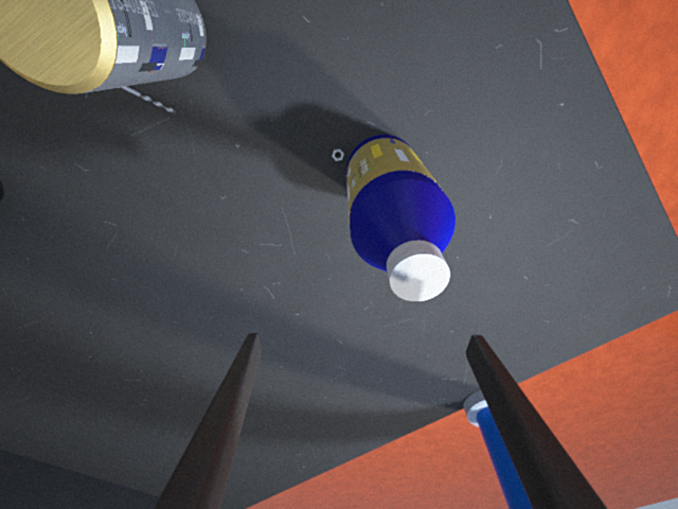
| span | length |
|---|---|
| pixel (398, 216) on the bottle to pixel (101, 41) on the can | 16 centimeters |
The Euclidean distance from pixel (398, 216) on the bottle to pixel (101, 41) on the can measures 16 centimeters.
